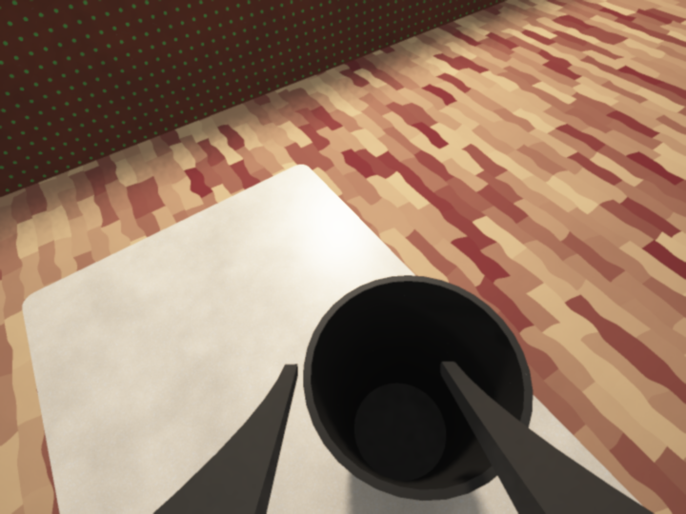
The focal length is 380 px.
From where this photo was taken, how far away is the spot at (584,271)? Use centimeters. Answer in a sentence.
The spot at (584,271) has a depth from the camera of 28.7 centimeters.
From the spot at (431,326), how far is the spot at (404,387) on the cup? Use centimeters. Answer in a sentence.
Measured point to point, the spot at (404,387) on the cup and the spot at (431,326) are 7 centimeters apart.
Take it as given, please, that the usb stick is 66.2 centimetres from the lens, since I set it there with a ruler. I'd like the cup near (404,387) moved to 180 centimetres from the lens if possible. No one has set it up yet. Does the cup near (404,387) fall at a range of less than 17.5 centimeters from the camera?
No
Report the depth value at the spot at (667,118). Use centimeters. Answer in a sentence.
In camera coordinates, the spot at (667,118) has a depth of 38.6 centimeters.
